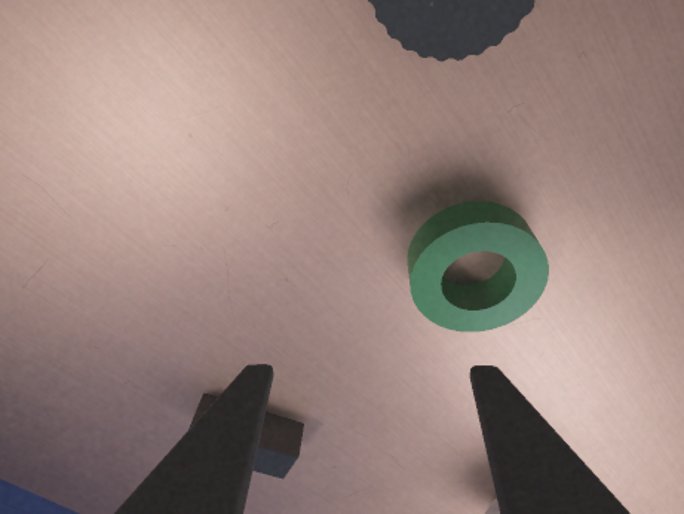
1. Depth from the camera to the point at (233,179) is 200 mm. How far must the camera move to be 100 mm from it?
It works out to 100 mm.
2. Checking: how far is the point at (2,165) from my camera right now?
204 mm.
